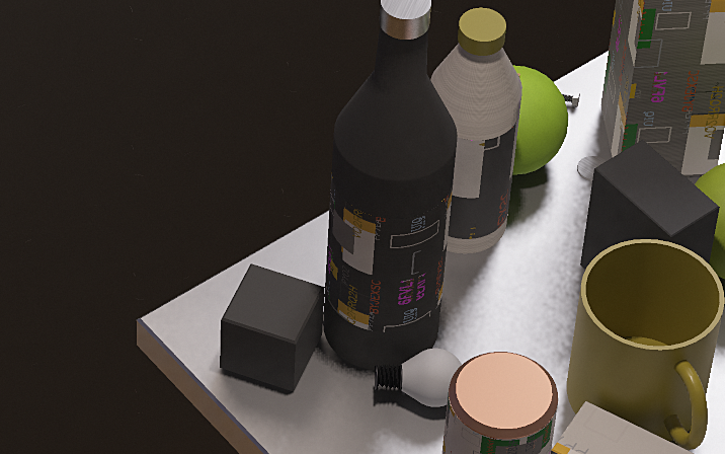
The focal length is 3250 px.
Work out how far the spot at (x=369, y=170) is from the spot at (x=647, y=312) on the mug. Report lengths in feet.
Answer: 0.8 ft.
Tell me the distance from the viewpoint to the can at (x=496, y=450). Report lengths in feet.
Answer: 6.4 ft.
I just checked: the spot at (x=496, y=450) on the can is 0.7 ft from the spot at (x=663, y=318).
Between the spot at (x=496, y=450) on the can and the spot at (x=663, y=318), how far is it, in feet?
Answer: 0.7 ft.
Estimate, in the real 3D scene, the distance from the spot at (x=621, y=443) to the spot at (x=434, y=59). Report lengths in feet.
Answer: 2.7 ft.
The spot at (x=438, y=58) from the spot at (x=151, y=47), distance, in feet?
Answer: 1.2 ft.
